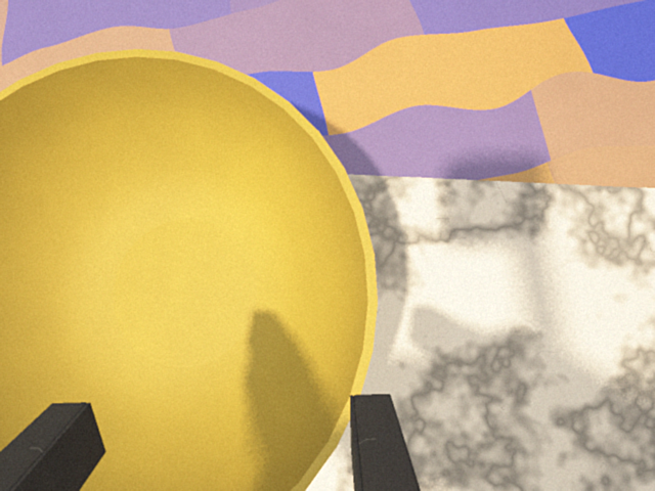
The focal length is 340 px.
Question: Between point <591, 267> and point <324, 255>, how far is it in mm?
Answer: It's about 122 millimeters.

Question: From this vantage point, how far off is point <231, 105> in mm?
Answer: It's 132 millimeters away.

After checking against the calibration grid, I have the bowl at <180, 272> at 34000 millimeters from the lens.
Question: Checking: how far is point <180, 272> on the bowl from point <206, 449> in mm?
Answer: It comes to 76 millimeters.

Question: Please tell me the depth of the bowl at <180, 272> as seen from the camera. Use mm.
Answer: About 162 millimeters, going by the photo. Is 34000 millimeters a typo?

